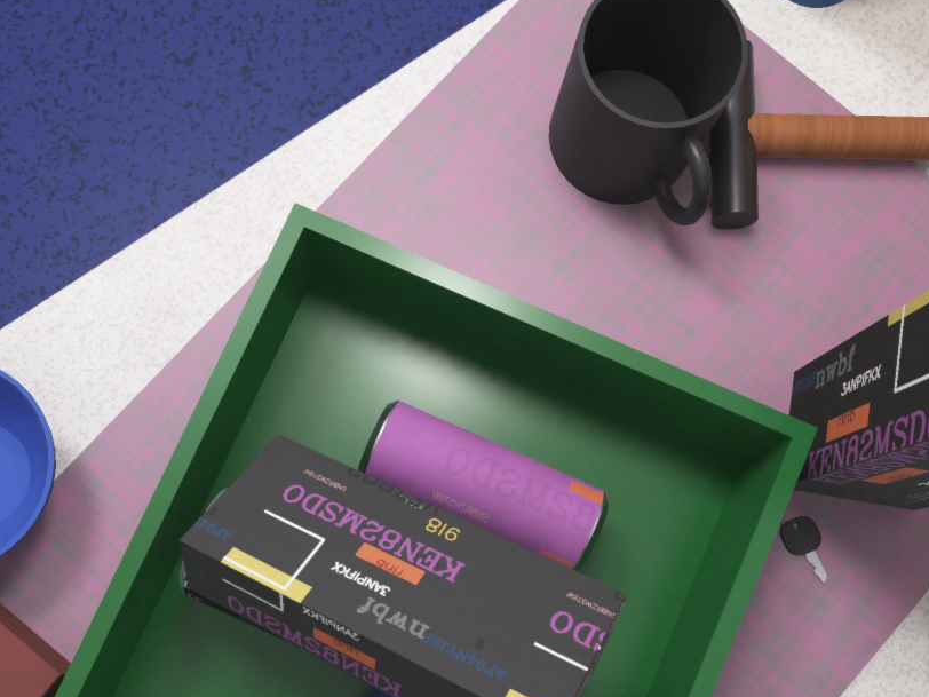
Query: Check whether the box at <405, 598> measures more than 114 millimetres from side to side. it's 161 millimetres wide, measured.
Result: Yes
